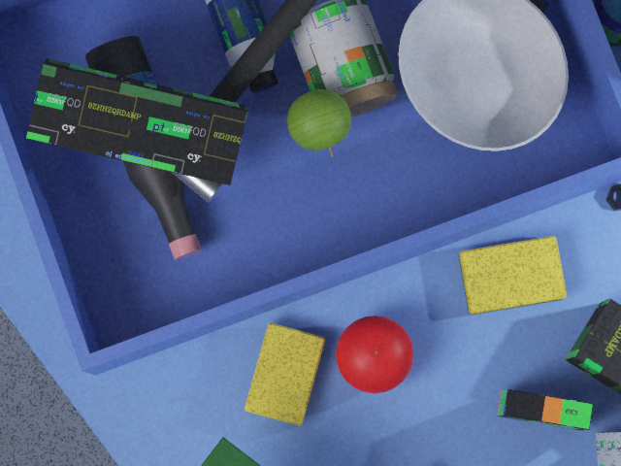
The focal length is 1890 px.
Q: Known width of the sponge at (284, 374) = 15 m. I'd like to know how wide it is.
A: I think there's been a mix-up: it looks like 0.06 m, not 15 m.
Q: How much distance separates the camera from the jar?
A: The jar sits about 1.9 m away.
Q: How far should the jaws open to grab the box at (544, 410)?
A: 0.03 m wide.
